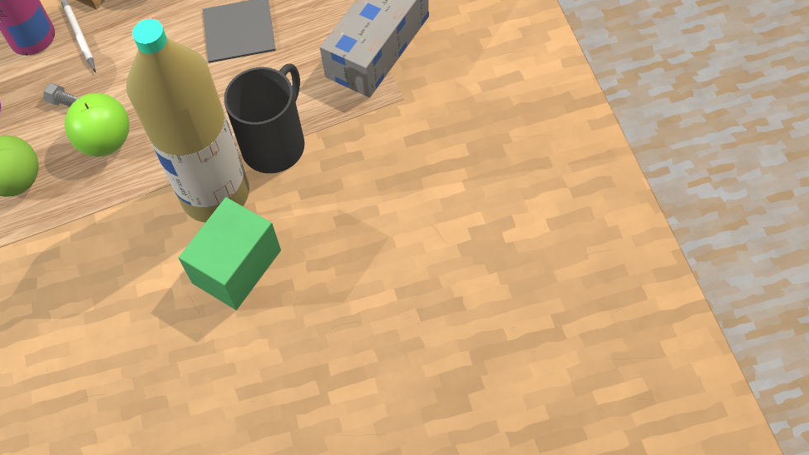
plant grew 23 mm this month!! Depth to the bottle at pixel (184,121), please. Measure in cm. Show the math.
Actual size ~ 8.4 cm
Opposite edges: (146, 132), (220, 101)
Apparent size = sqrt((220 - 146)**2 + (132 - 101)**2) = 80 px
Focal length ~ 990 px
Distance from the camera = focal length * actual size / apparent size = 990 * 8.4 / 80 = 104.0 cm
